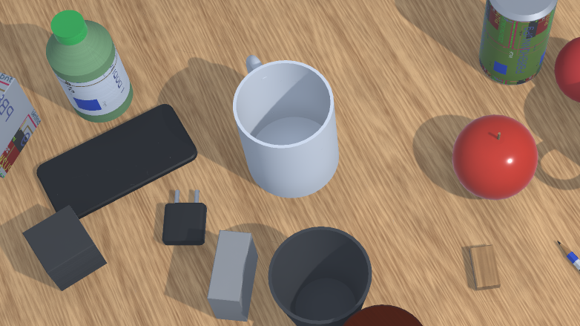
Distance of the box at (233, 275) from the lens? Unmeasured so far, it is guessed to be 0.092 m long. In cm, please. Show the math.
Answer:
Real span ≈ 8.1 cm
Edges: (225, 319), (240, 232)
Apparent span = √((240 − 225)² + (319 − 232)²) = 88 px
Focal length ≈ 1070 px
Distance = focal length × real span / apparent span = 1070 × 8.1 / 88 = 98.5 cm
